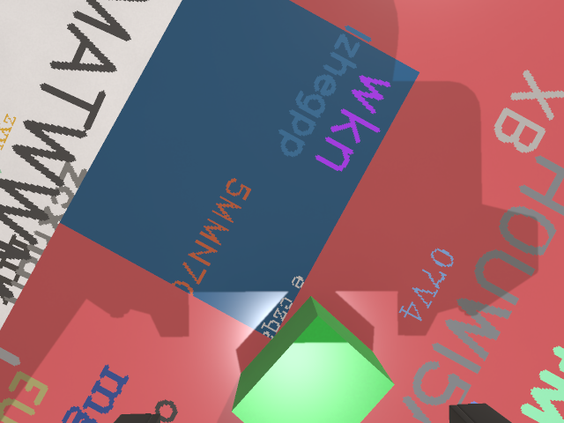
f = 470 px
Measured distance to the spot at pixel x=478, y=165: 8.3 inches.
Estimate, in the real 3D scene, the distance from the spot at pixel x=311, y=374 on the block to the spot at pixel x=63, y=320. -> It comes to 4.5 inches.
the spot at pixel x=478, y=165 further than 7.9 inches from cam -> Yes
